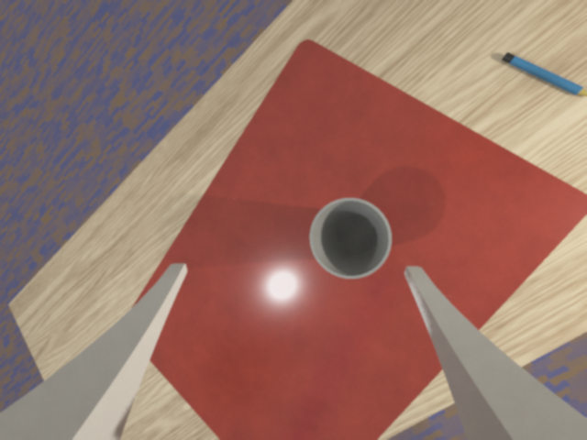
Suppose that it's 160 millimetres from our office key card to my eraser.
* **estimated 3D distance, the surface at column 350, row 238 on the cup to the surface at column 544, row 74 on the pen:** 302 millimetres
